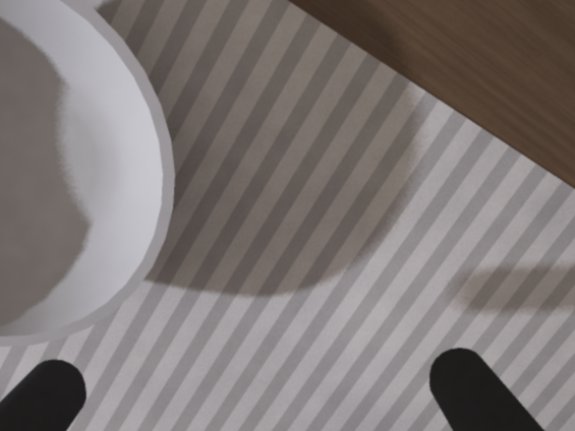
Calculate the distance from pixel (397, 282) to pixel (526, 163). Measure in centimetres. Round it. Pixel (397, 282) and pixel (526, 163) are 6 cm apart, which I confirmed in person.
The straight-line distance between pixel (397, 282) and pixel (526, 163) is 6 cm.
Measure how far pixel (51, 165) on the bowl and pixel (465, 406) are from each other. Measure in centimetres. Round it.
The Euclidean distance from pixel (51, 165) on the bowl to pixel (465, 406) measures 14 cm.
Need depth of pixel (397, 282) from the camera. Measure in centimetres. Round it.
The camera sees pixel (397, 282) at a depth of 16 cm.
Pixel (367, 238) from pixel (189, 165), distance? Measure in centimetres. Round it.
The distance from pixel (367, 238) to pixel (189, 165) is 7 cm.
